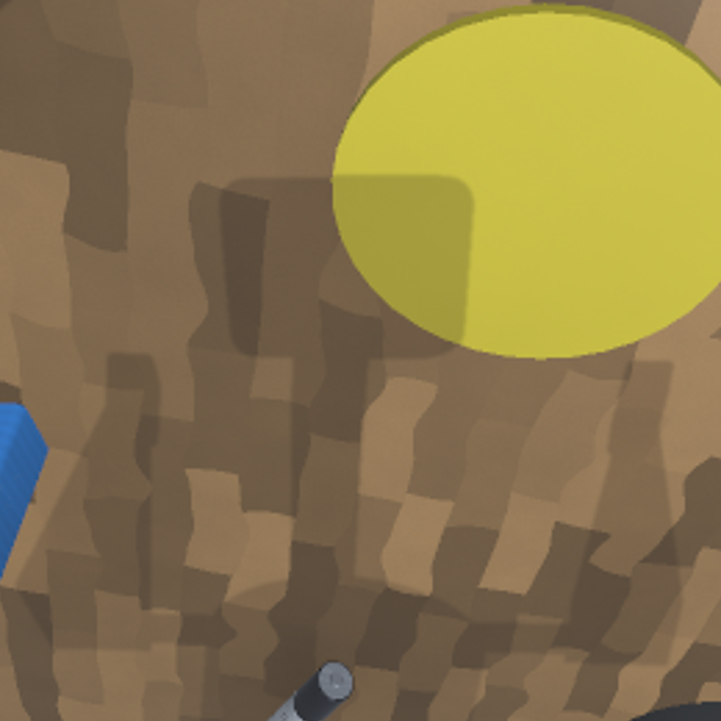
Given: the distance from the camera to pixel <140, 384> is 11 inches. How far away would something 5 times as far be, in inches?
55
